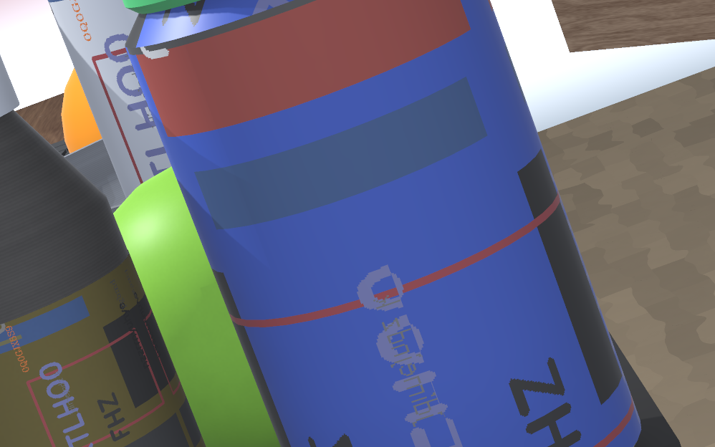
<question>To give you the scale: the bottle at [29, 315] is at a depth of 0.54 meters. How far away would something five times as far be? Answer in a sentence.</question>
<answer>It works out to 2.7 meters.</answer>
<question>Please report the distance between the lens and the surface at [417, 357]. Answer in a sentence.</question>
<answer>It's 0.52 meters away.</answer>
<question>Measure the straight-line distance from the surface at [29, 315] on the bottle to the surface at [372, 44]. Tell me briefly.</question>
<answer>Straight line: 0.1 meters.</answer>
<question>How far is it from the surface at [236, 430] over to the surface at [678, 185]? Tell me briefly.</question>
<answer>4.362 meters</answer>
